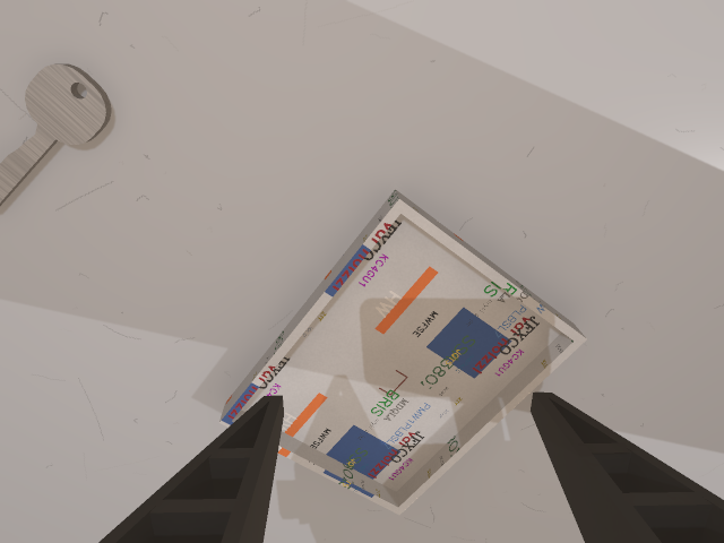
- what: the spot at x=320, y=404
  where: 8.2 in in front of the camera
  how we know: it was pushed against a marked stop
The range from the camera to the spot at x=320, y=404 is 8.2 in.
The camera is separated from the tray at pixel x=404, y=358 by 7.9 in.
